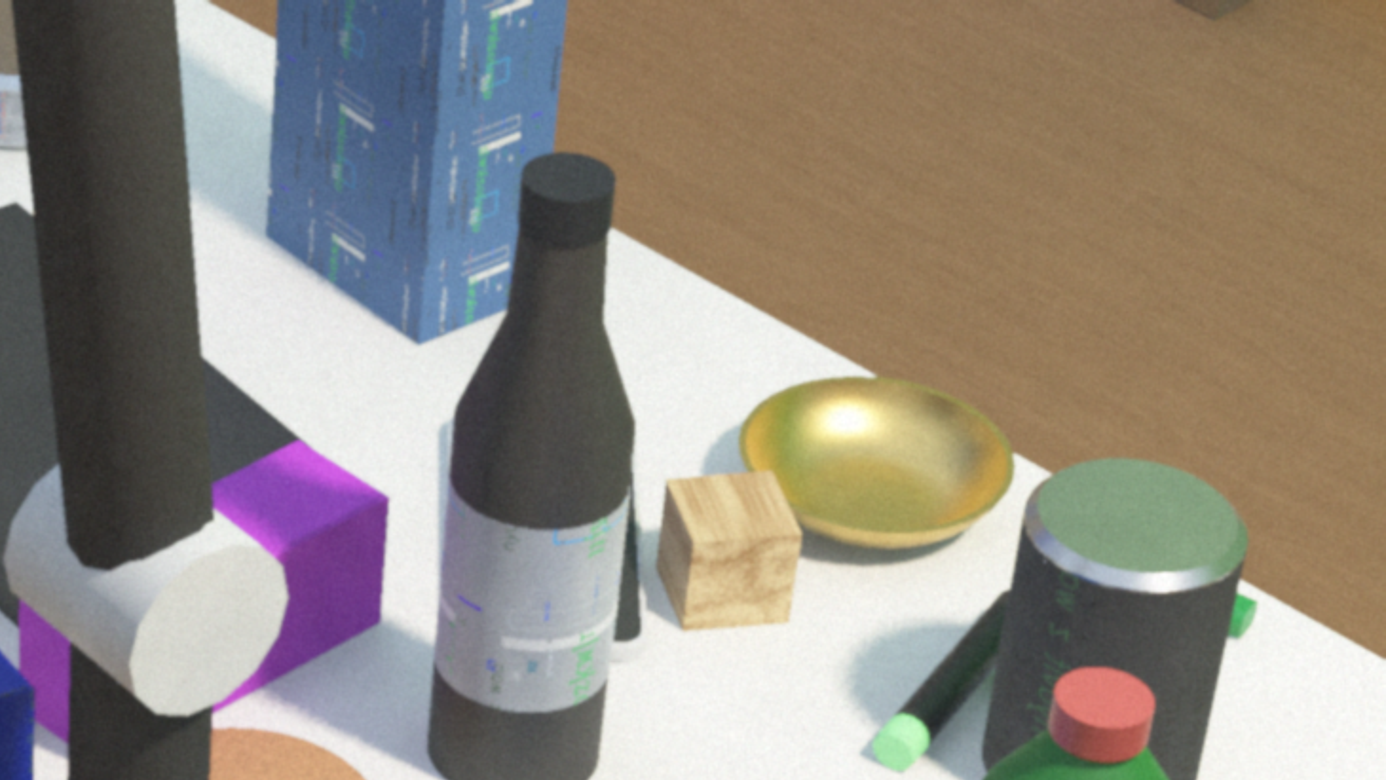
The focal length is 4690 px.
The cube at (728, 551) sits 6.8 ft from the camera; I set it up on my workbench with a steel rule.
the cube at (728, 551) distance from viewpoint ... 6.8 ft
